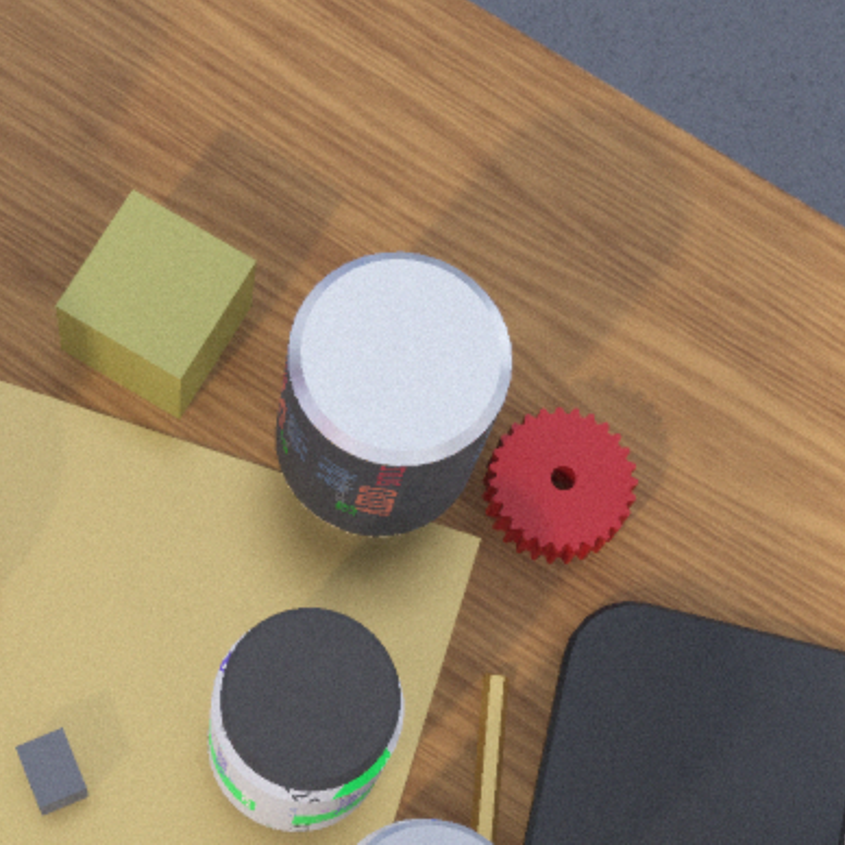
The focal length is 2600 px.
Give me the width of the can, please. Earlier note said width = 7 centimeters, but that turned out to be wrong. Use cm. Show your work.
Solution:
Distance from the camera ≈ 85.4 cm
Endpoints: (288, 349), (487, 438)
Apparent size = sqrt((487 - 288)^2 + (438 - 349)^2) = 218 px
Actual size = distance from the camera * apparent size / focal length = 85.4 * 218 / 2600 = 7.2 cm
